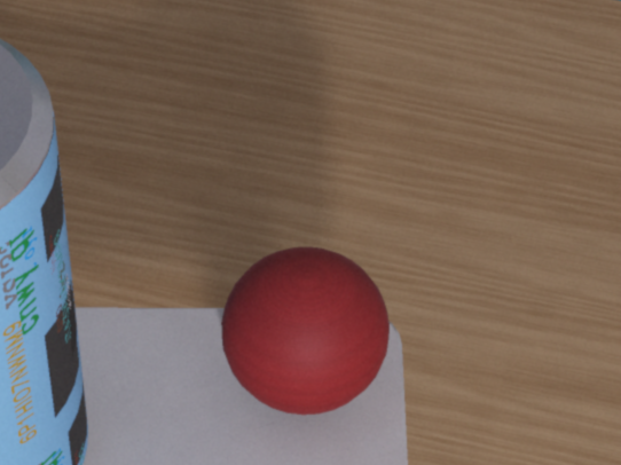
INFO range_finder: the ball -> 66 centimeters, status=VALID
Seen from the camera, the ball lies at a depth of 66 centimeters.
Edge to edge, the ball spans 5.5 centimeters.
